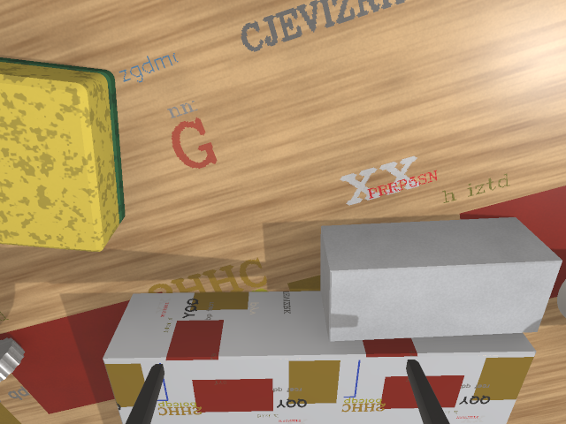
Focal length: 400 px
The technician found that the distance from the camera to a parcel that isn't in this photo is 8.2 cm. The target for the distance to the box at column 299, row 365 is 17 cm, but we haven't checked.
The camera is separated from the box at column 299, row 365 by 15 cm.
